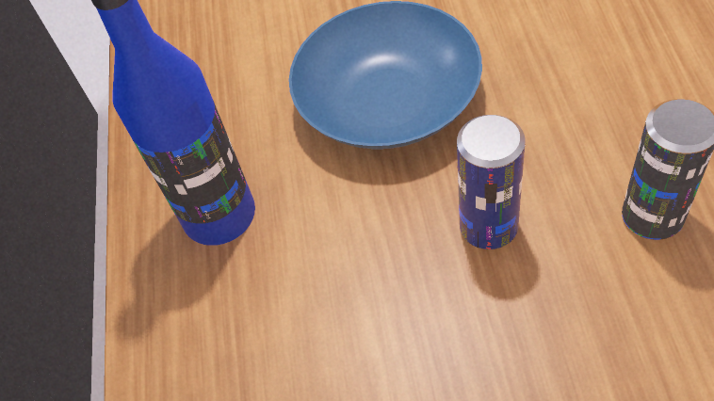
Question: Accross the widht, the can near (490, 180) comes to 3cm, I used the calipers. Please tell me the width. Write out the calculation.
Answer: Actual span ≈ 3.0 cm (your figure)
So the width is 3.0 cm.
